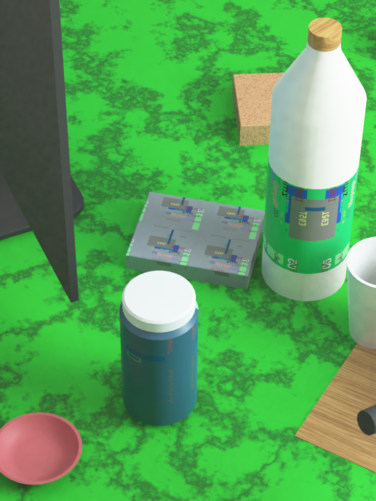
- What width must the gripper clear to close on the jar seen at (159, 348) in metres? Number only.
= 0.07
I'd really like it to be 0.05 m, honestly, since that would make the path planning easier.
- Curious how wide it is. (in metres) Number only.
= 0.07
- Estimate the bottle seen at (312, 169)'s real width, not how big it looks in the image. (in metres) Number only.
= 0.09
